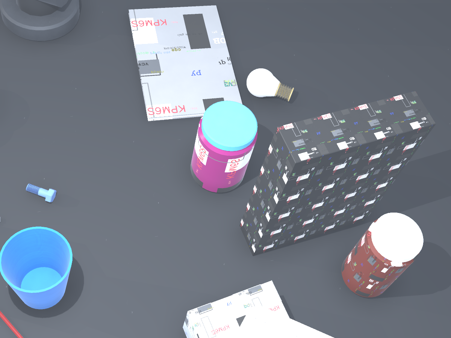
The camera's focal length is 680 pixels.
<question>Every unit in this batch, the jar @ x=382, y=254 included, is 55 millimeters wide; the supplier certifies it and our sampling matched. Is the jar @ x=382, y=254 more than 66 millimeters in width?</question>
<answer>no</answer>
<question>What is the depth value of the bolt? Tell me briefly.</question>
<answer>761 millimeters.</answer>
